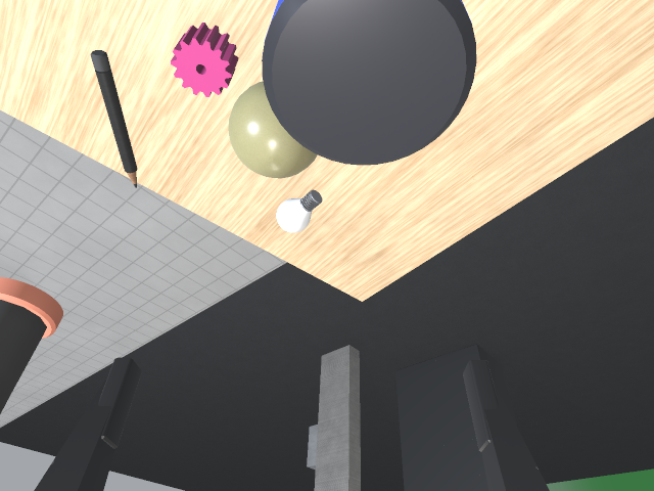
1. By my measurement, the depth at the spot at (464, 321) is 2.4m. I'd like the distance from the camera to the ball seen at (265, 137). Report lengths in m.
0.277
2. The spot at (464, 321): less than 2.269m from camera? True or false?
False
